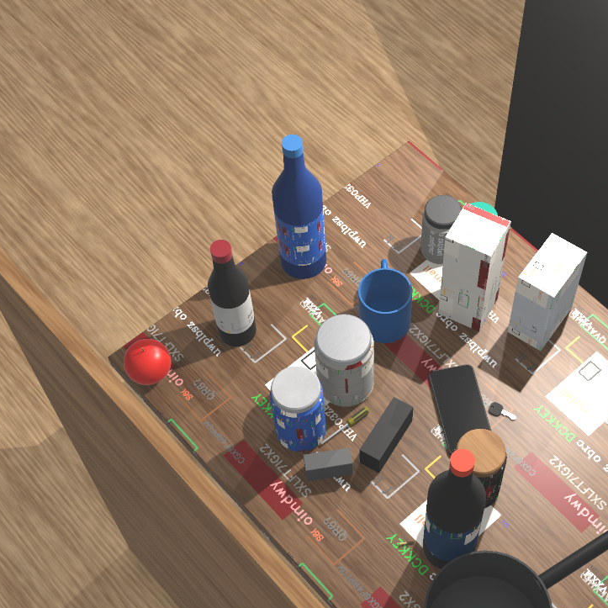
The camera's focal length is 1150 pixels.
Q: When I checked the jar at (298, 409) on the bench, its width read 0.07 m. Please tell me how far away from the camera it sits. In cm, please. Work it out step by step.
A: True size = 7.0 cm (your figure)
Opposite edges: (272, 412), (324, 405)
Size in the image = √((324 − 272)² + (412 − 405)²) = 52 px
Depth = focal length × true size / size in the image = 1150 × 7.0 / 52 = 154.8 cm
